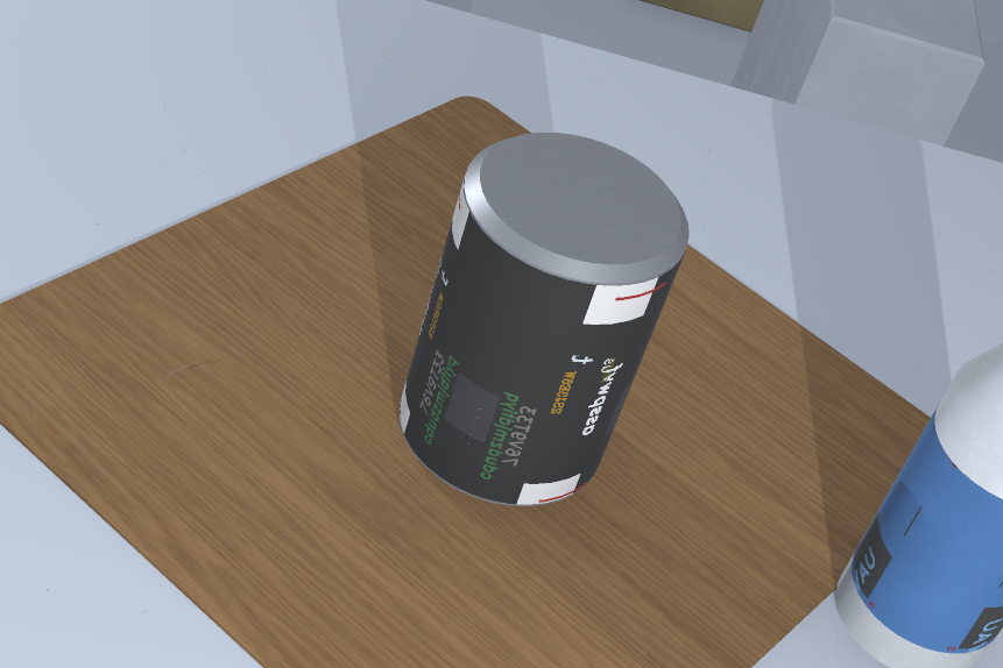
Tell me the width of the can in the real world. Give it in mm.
72 mm.
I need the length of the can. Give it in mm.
126 mm.
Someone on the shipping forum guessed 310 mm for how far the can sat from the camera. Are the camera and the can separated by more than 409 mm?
Yes.
